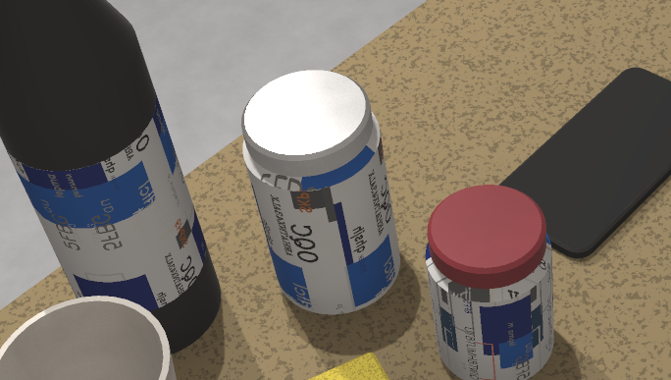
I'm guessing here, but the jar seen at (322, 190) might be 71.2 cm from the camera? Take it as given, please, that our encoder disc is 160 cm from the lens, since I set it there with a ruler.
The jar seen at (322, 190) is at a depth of 59.8 cm.
